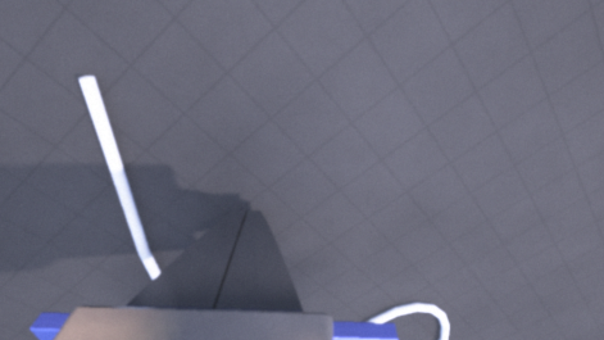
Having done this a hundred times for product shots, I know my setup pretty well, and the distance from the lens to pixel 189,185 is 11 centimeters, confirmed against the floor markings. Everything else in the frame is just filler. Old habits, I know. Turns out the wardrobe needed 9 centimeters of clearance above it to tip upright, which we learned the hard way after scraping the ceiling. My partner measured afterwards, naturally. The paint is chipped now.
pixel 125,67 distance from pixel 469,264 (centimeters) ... 16
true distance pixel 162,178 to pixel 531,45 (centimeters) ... 13
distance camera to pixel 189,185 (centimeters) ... 11
